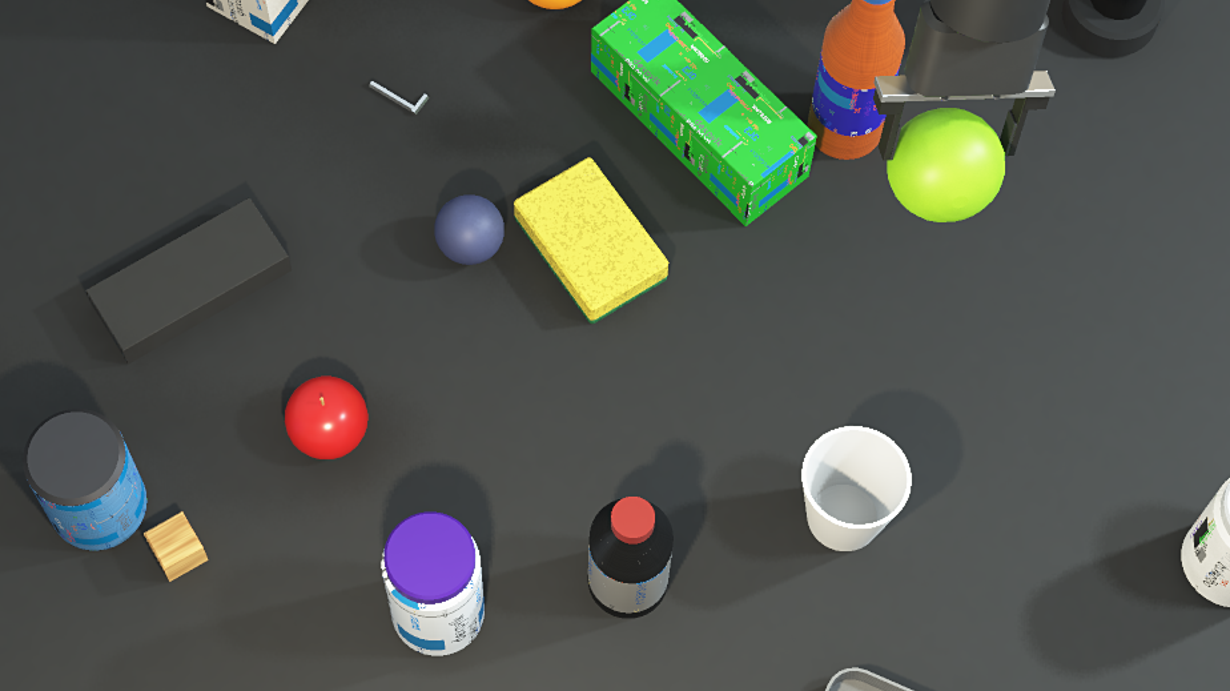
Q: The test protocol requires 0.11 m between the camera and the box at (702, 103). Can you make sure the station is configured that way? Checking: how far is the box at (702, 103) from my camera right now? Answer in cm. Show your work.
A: Physical size ≈ 19.7 cm
Opposite edges: (613, 12), (790, 190)
Size in the image = √((790 - 613)² + (190 - 12)²) = 251 px
Focal length ≈ 2460 px
Distance from the camera = focal length · physical size / size in the image = 2460 · 19.7 / 251 = 193.1 cm
